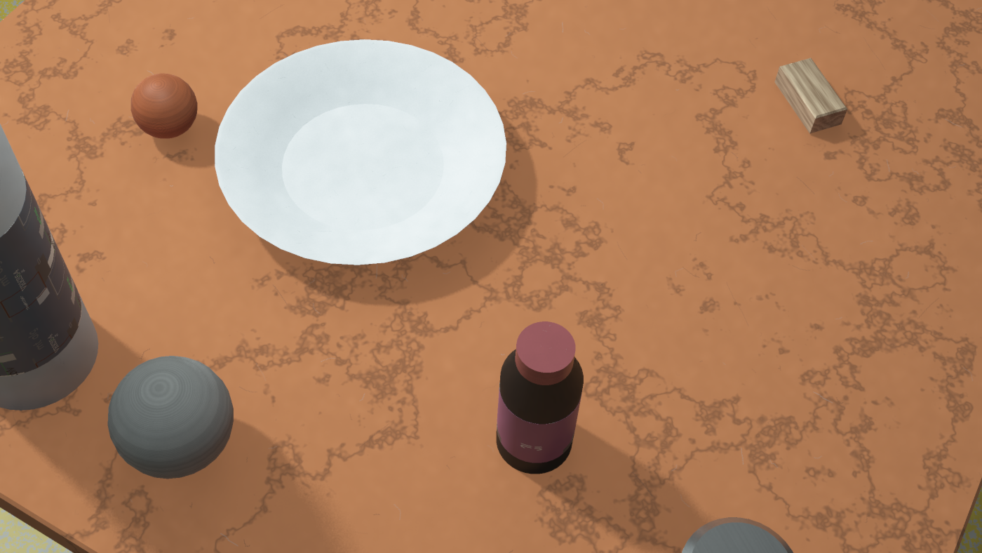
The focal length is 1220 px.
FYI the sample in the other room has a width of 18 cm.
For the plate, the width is 18.6 cm.
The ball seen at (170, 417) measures 6.5 cm across.
